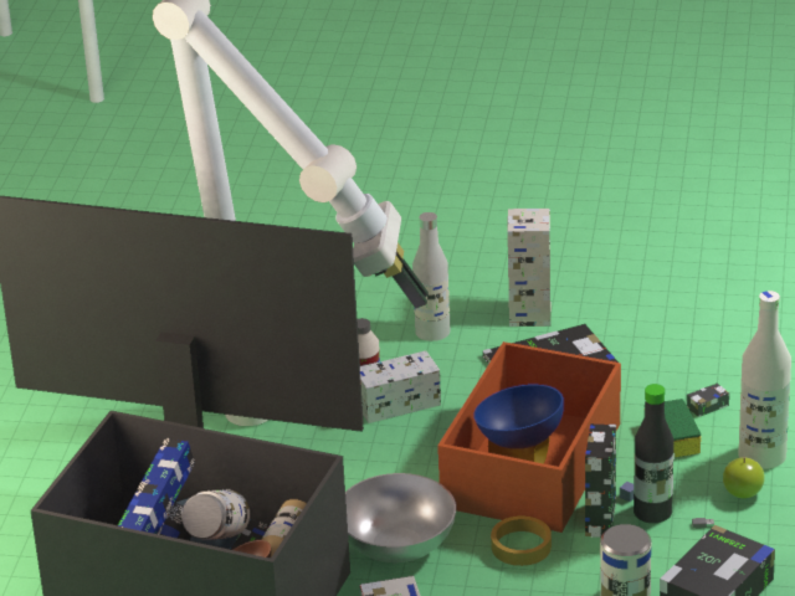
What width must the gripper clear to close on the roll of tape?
0.3 feet
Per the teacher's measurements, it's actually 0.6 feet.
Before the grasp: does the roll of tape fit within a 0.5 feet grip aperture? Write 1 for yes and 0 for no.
0
